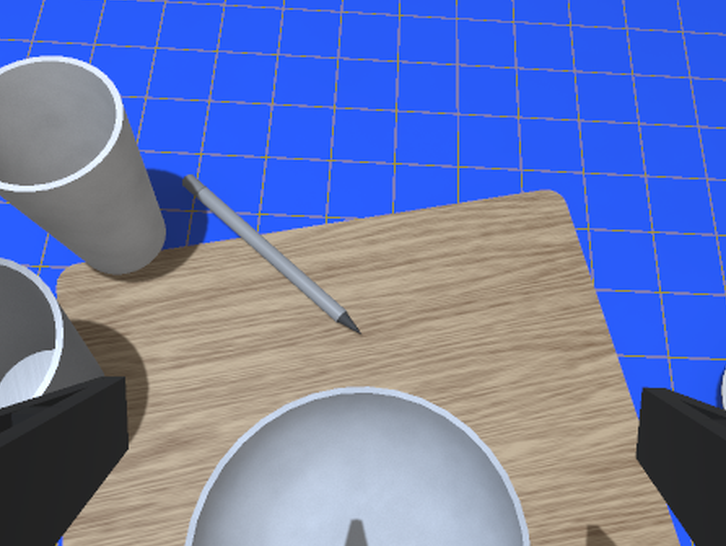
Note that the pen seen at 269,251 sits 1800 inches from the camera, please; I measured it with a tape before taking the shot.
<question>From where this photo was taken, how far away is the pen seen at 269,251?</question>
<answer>1800 inches can't be right. It looks like about 16 inches.</answer>
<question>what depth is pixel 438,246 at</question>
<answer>16.5 inches.</answer>
